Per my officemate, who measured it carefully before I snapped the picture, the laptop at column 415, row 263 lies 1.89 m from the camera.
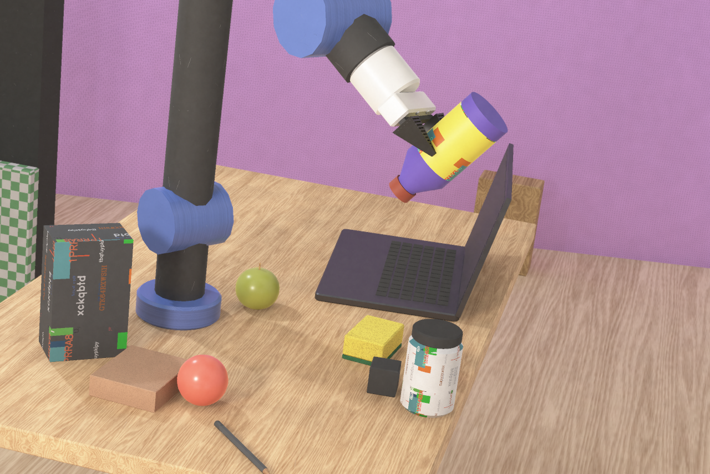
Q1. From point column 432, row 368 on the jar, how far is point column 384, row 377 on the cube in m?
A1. 0.08 m.

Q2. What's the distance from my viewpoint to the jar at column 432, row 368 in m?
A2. 1.44 m.

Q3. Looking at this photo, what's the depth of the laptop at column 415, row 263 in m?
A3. 1.89 m.

